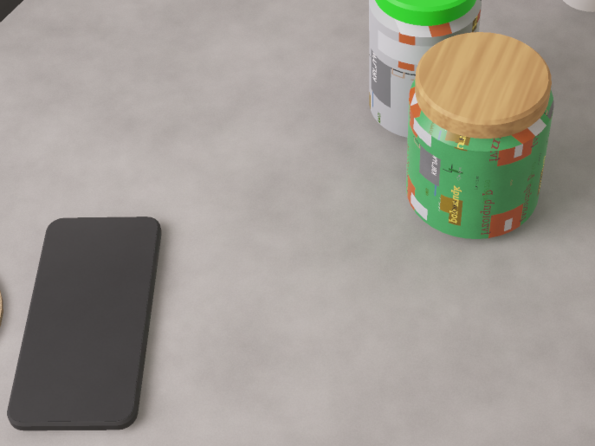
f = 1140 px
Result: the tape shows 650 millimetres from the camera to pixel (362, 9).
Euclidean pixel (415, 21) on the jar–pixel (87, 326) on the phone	203 millimetres.
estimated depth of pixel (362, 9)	650 millimetres.
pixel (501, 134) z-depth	483 millimetres.
